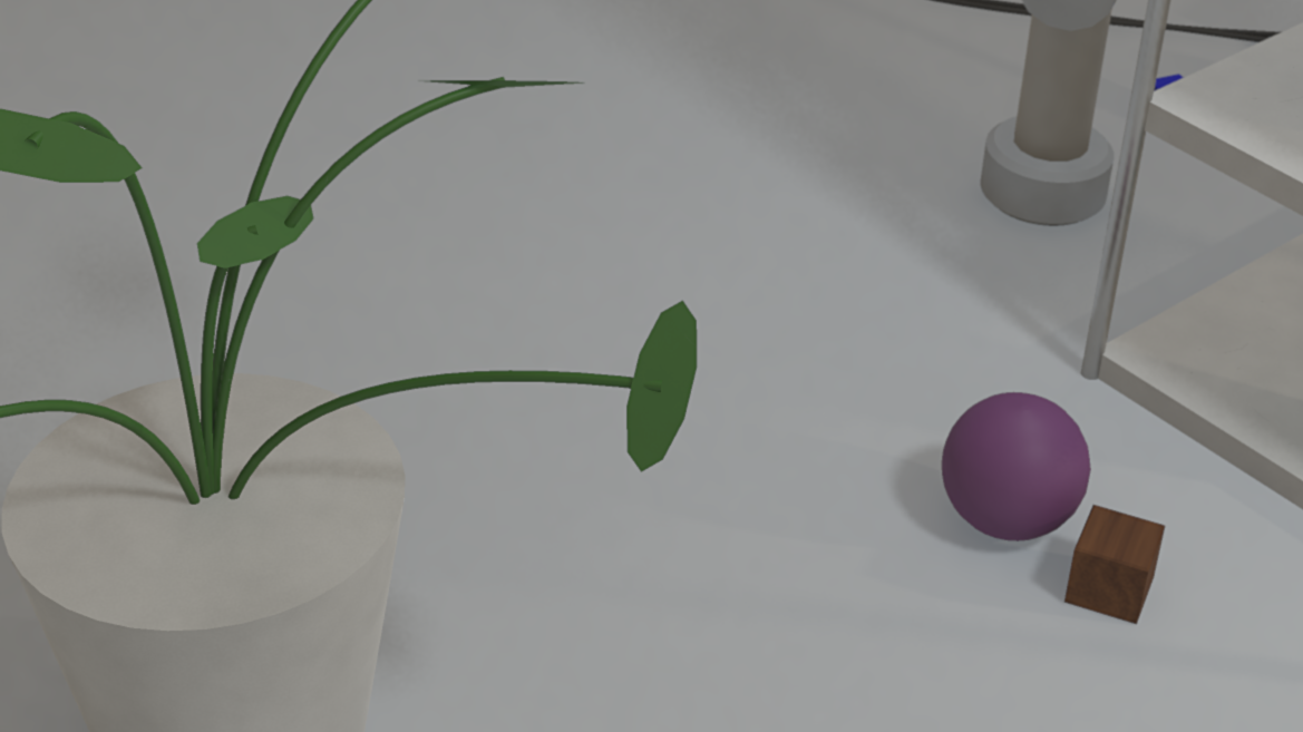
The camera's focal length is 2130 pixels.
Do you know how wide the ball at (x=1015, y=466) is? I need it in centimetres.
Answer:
Approx. 6.5 cm
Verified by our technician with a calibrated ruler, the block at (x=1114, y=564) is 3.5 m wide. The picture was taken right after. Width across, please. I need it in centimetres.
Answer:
That 3.5 m doesn't fit this picture. I'd estimate 3.5 cm.
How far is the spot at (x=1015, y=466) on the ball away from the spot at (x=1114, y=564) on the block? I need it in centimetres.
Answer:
Approx. 5.9 cm
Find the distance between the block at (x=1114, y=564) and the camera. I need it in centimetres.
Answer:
Approx. 91.1 cm
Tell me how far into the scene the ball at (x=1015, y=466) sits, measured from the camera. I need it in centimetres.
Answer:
Approx. 92.3 cm
